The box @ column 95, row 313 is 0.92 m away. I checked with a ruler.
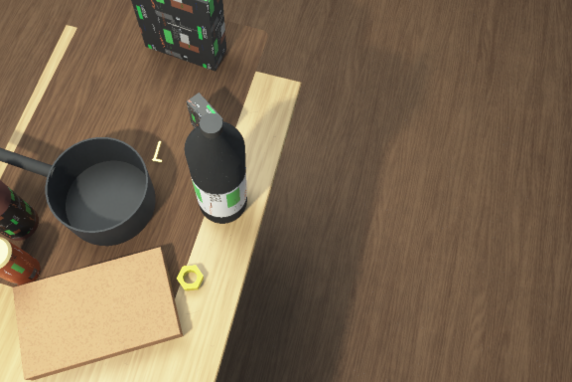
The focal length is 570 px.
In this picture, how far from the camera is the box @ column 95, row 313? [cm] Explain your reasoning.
Distance from the camera = 92.0 cm (from the question)
So the depth is 92.0 cm.
